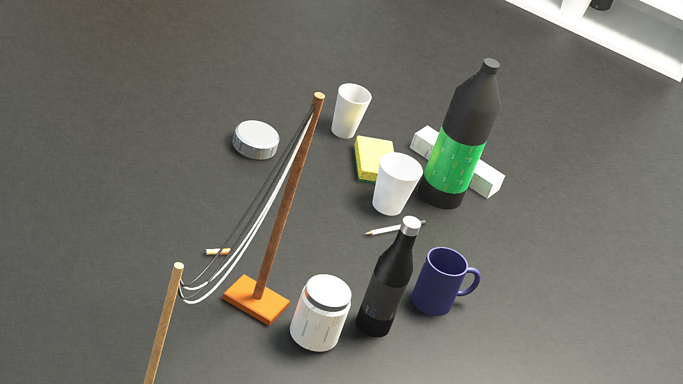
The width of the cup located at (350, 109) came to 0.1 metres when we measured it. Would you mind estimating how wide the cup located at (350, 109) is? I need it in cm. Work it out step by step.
Actual size = 10.0 cm, as given
So the width is 10.0 cm.
